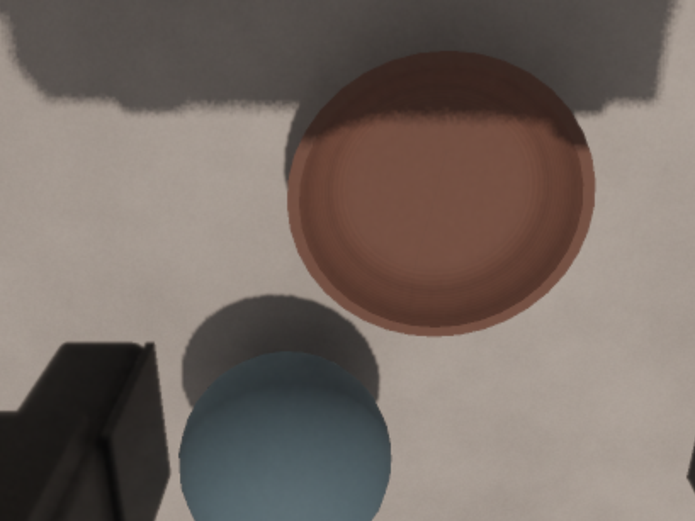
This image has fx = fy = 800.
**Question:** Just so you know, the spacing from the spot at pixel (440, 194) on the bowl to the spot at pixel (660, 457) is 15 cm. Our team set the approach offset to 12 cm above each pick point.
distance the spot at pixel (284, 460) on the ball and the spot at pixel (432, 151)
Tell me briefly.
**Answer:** 10.8 cm

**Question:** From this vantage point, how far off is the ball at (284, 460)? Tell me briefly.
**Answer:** It's 23.9 cm away.

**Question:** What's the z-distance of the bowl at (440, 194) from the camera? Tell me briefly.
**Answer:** 26.4 cm.

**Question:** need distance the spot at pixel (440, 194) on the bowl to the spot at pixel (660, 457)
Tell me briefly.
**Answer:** It's 15 cm.

